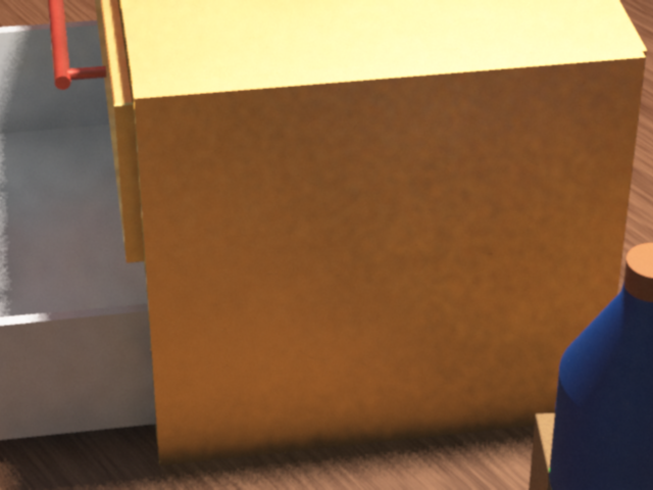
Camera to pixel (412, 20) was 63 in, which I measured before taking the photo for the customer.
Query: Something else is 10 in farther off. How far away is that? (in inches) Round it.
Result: 73 in.
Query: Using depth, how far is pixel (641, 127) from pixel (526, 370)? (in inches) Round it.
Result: About 21 in.
